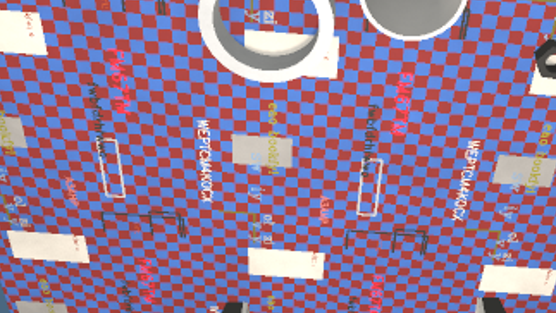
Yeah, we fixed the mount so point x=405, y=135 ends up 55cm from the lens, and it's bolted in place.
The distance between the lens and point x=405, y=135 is 55cm.
